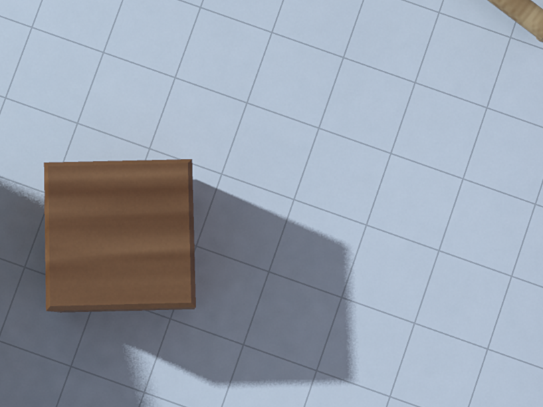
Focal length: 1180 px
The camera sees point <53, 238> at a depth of 22.2 centimetres.
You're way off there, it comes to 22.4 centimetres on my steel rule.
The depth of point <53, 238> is 22.4 centimetres.
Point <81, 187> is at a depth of 22.5 centimetres.
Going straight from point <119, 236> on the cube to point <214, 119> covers 4.4 centimetres.
